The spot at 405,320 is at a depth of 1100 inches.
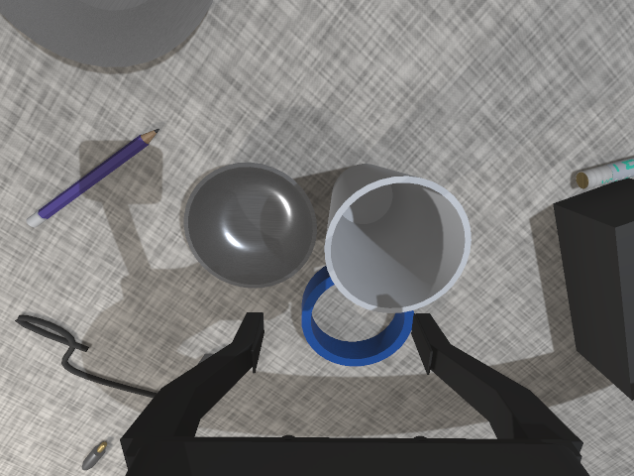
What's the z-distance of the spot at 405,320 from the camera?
It looks closer to 11.3 inches, so I'd double-check that 1100 inches.
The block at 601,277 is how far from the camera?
10.1 inches.
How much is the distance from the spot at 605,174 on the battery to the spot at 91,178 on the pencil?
14.8 inches.
